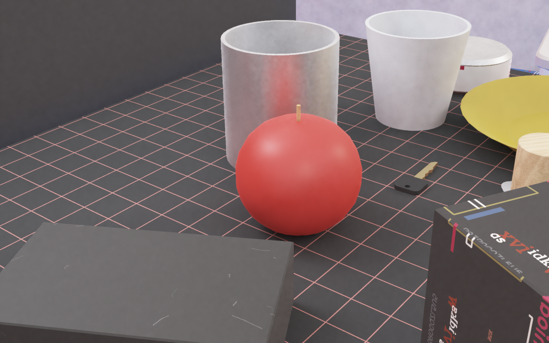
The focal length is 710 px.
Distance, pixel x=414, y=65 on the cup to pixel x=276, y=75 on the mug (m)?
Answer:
0.136 m
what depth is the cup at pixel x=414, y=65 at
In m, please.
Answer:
0.571 m
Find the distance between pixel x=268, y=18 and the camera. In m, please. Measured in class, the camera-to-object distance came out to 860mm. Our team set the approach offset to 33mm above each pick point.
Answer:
0.86 m
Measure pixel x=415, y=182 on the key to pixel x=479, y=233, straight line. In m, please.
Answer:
0.28 m
